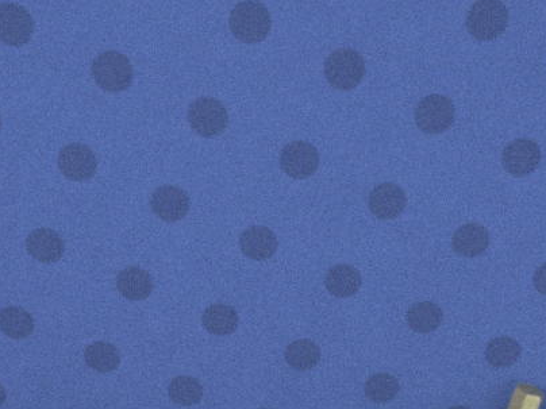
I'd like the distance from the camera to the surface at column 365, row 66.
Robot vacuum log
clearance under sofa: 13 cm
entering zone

approximately 21 cm

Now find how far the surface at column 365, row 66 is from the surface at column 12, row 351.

approximately 14 cm

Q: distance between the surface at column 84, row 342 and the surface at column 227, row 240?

approximately 6 cm

